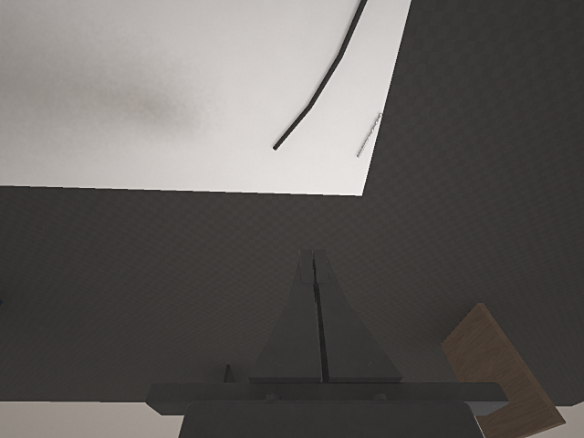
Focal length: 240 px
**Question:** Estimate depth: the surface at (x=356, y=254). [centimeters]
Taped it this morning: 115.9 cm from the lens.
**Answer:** From what you told me, 115.9 cm.

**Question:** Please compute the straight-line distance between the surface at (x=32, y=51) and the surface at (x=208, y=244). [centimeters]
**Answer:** Straight line: 101.6 cm.

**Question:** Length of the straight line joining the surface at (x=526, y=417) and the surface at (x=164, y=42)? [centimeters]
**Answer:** 182 cm

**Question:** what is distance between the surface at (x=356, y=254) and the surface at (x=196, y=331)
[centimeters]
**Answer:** 120.9 cm

